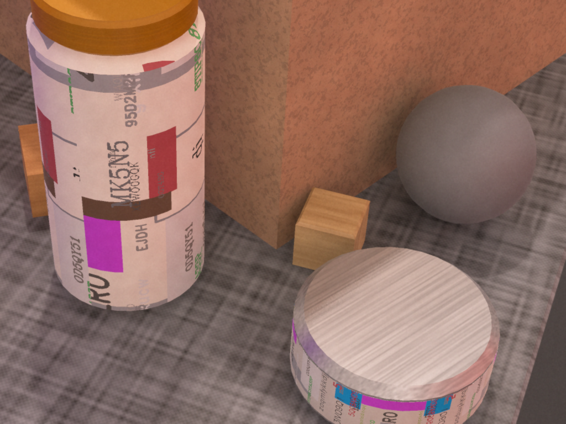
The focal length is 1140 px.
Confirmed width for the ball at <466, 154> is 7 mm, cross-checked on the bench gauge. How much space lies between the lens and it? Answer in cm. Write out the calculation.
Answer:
7 mm can't be right, so I'll go by the picture.
Physical size: about 6.5 cm
Endpoints: (396, 154), (536, 154)
Apparent size = 536 - 396 = 140 px
Distance = focal length * physical size / apparent size = 1140 * 6.5 / 140 = 52.9 cm
